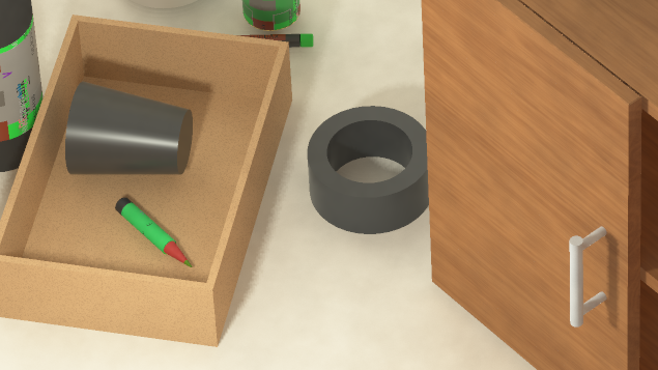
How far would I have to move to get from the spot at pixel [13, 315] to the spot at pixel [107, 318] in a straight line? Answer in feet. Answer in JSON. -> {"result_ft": 0.3}
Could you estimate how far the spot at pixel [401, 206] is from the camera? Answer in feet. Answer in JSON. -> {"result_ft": 14.2}
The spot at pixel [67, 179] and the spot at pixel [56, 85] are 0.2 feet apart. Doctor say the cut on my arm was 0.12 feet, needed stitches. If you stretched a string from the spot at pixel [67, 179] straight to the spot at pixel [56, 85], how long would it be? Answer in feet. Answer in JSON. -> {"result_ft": 0.2}
